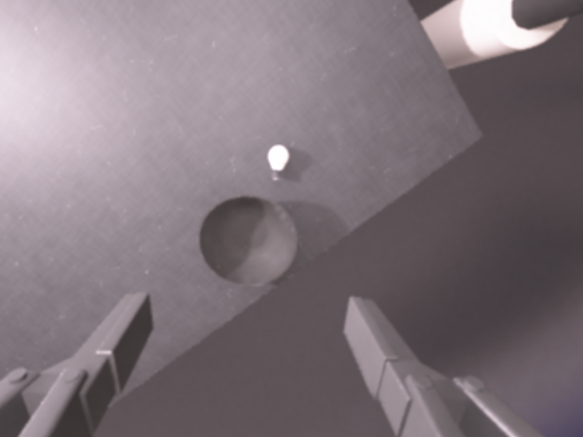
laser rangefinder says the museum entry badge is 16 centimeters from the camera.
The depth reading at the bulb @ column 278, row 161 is 40 centimeters.
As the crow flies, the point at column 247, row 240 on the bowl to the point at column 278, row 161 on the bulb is 14 centimeters.
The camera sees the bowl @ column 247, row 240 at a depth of 46 centimeters.
